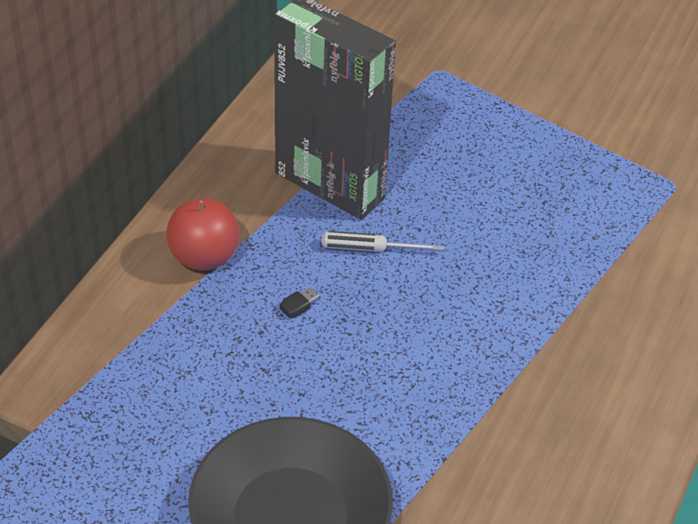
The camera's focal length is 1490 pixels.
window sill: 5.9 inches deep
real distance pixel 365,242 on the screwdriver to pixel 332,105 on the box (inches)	4.8
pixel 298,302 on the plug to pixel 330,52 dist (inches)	8
